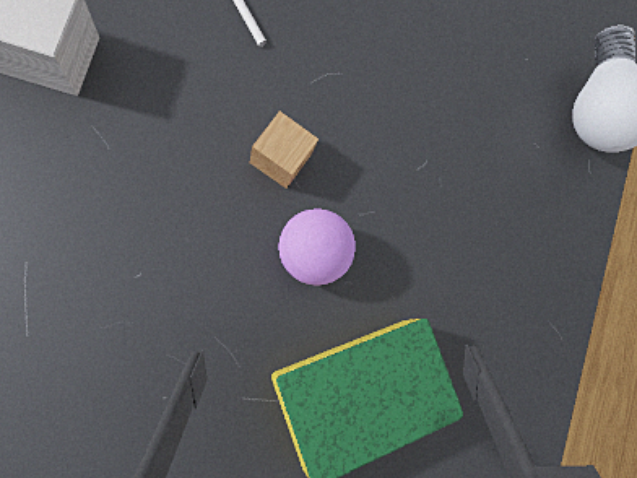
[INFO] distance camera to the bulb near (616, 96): 31.1 centimetres
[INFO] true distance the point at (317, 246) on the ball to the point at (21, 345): 16 centimetres
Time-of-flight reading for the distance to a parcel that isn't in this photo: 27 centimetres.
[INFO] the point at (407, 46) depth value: 34.4 centimetres
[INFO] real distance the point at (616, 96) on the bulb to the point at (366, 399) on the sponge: 24.6 centimetres
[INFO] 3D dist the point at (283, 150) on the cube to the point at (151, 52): 10.4 centimetres
